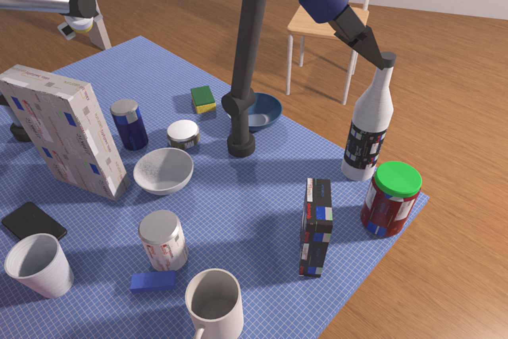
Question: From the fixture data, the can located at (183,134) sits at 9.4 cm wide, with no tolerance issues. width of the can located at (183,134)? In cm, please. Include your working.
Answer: Physical span = 9.4 cm (given)
Answer: 9.4 cm
